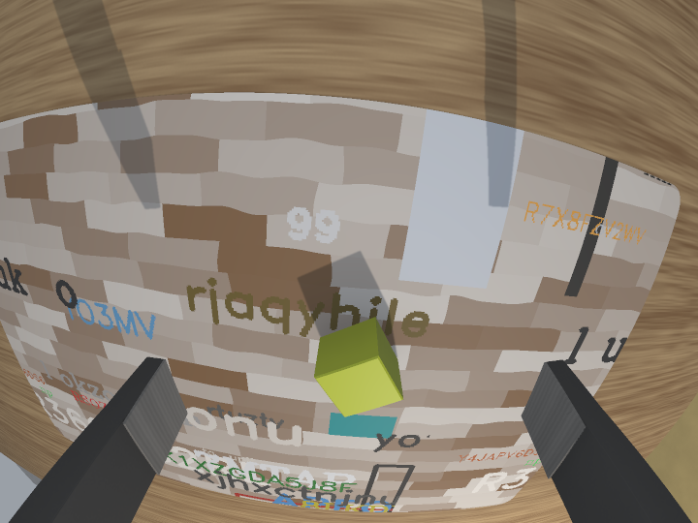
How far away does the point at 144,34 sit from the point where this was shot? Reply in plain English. 0.086 m or so.
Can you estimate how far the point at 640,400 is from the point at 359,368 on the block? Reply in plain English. About 0.218 m.
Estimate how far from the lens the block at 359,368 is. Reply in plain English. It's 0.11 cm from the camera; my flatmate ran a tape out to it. It looks closer to 0.11 m, so I'd double-check that 0.11 cm.
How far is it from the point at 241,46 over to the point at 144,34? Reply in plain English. I get 0.04 m.
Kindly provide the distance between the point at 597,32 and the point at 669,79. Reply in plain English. Close to 0.046 m.
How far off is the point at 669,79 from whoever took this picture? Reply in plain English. 0.083 m, roughly.
